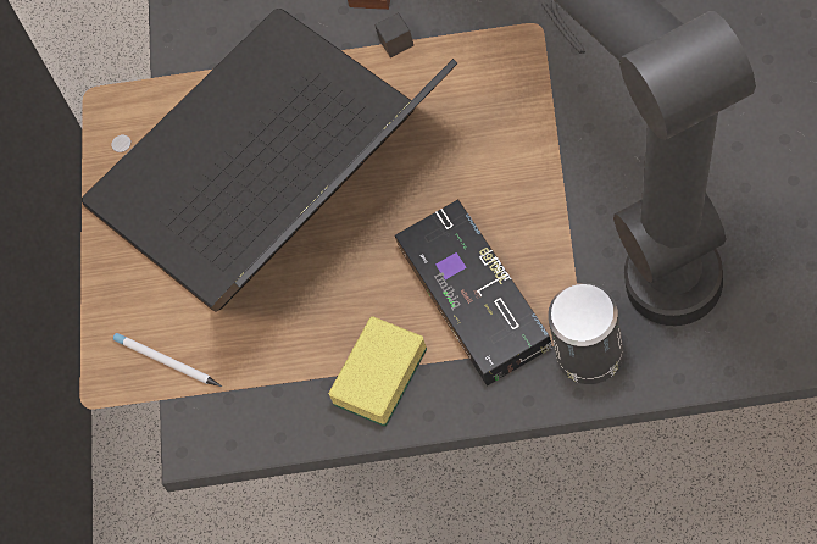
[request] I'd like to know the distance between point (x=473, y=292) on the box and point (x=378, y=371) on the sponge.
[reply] 0.14 metres.
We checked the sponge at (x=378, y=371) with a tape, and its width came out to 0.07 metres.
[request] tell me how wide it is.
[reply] 0.07 metres.
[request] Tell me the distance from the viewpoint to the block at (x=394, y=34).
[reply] 2.36 metres.
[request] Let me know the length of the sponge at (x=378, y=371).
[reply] 0.1 metres.
